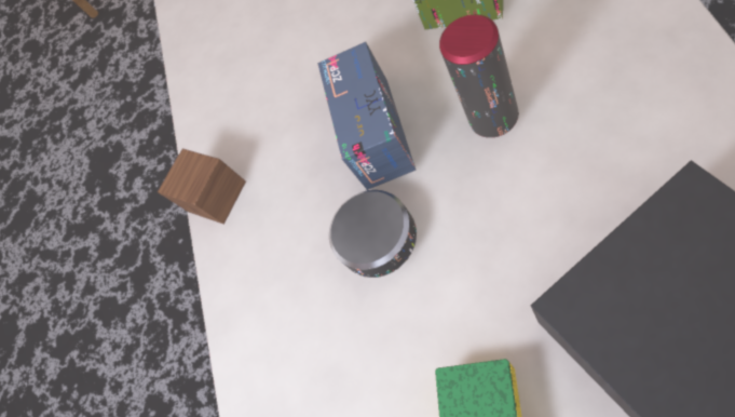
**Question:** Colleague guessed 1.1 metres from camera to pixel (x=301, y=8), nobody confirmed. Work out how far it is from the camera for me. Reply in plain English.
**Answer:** Maybe 0.814 metres.

